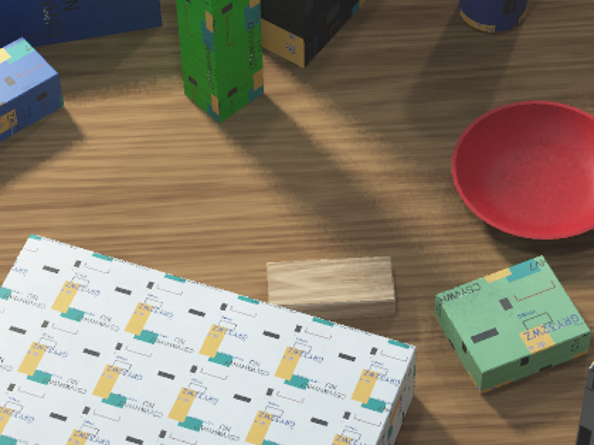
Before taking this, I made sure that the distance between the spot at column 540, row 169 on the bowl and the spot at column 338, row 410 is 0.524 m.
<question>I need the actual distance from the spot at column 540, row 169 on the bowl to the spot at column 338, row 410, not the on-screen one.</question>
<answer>0.524 m</answer>
